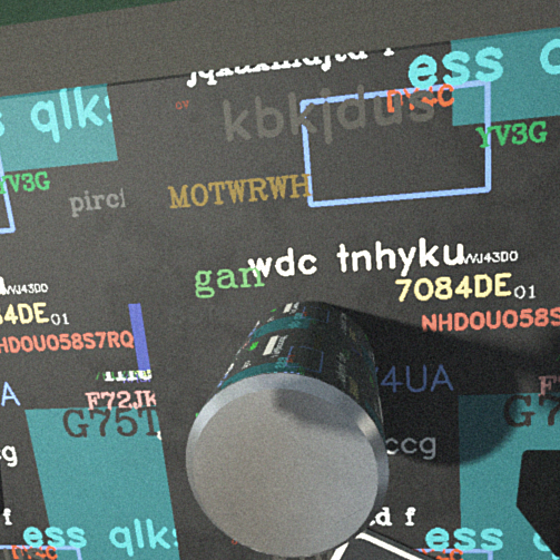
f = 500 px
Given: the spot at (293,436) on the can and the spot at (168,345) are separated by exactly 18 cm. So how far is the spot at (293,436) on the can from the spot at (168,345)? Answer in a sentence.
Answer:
It's 18 cm, as stated.
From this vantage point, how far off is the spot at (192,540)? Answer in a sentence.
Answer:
That's 41 cm.
